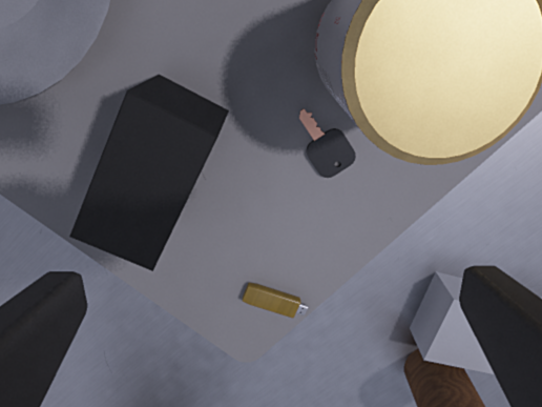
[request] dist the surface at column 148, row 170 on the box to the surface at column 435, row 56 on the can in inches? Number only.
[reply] 5.3
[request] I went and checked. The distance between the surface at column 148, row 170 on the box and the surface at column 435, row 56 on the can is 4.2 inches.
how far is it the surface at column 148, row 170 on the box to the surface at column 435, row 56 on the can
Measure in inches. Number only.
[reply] 4.2
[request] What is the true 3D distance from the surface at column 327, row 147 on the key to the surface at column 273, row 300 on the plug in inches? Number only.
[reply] 3.5
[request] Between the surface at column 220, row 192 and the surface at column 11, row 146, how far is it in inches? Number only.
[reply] 3.9
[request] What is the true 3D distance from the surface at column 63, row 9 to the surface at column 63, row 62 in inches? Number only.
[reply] 0.8
